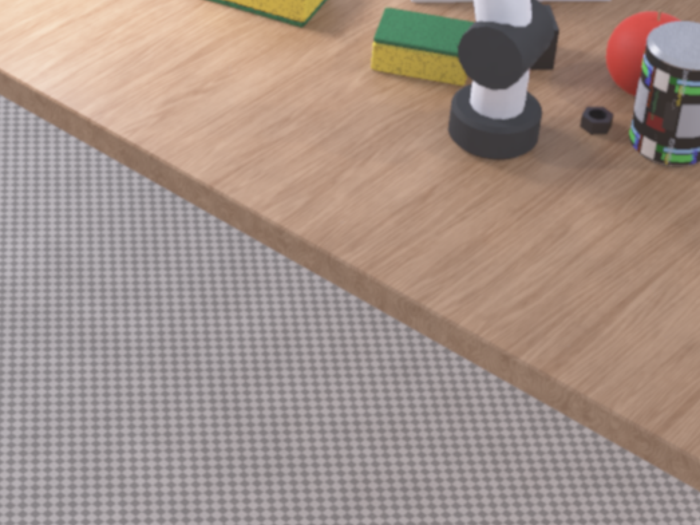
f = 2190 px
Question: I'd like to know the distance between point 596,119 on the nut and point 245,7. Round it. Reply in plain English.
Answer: Looks like 0.4 meters.

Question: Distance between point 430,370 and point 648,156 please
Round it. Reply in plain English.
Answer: Looks like 1.2 meters.

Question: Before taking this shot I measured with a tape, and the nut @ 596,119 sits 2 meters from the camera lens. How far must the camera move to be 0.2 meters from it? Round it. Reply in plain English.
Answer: That comes to 1.8 meters.

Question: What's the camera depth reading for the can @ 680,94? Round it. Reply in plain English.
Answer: The depth is 1.9 meters.

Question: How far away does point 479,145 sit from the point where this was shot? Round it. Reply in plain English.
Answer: 2 meters from the camera.

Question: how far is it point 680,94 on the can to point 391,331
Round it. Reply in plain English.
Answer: Straight line: 1.4 meters.

